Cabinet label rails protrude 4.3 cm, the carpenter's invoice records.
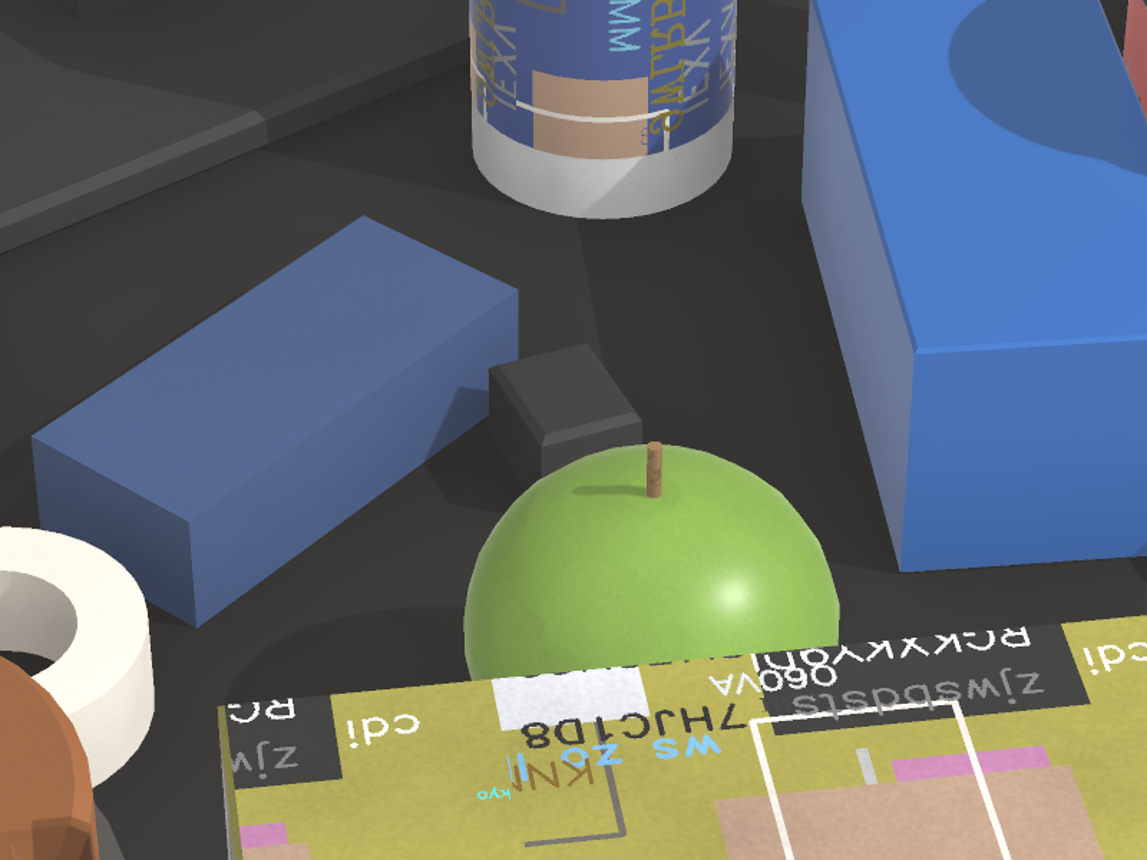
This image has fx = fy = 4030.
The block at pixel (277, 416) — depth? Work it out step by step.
Actual span: about 4.7 cm
Opposite edges: (211, 317), (353, 512)
Span in pixels = sqrt((353 - 211)^2 + (512 - 317)^2) = 241 px
Depth = focal length * actual span / span in pixels = 4030 * 4.7 / 241 = 78.6 cm
